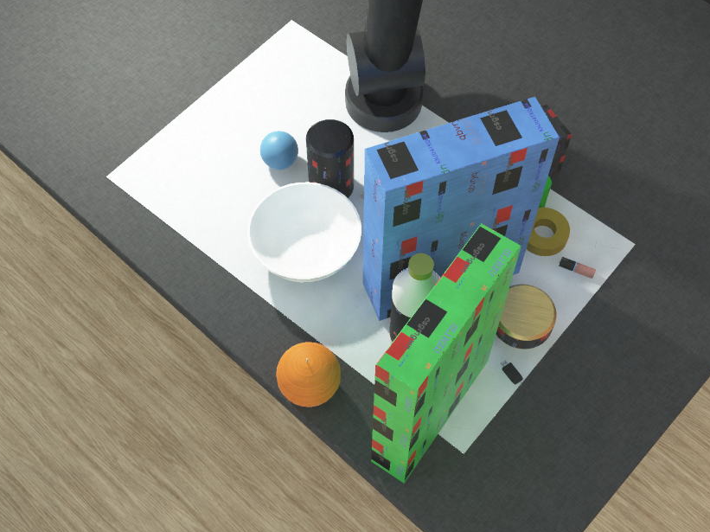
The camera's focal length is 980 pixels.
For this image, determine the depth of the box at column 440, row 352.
986 mm
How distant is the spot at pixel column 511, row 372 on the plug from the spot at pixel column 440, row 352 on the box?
336 mm
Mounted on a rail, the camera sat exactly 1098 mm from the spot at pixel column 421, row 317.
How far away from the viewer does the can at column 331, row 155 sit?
1452 mm
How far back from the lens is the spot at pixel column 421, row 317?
1098 mm
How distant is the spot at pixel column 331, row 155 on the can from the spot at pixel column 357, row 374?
325 mm
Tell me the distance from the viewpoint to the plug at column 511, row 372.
1413 mm
